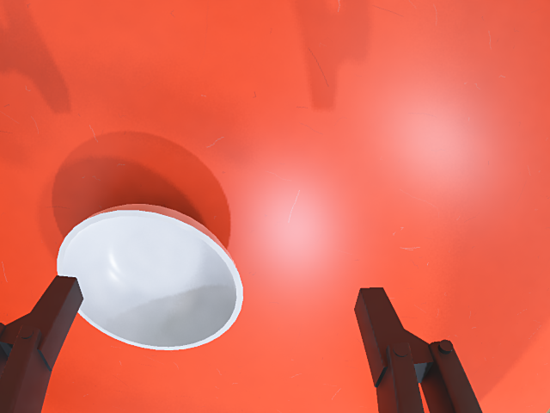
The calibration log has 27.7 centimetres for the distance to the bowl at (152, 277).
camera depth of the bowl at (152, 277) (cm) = 27.7
